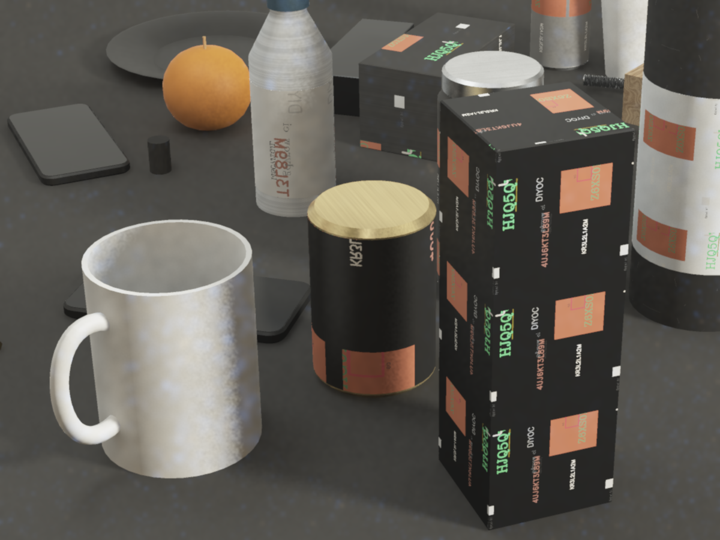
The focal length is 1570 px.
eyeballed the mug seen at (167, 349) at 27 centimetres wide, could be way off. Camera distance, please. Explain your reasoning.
Physical span ≈ 11.3 cm
Endpoints: (53, 356), (257, 344)
Apparent span = sqrt((257 - 53)^2 + (356 - 344)^2) = 204 px
Distance = focal length * physical span / apparent span = 1570 * 11.3 / 204 = 87.0 cm
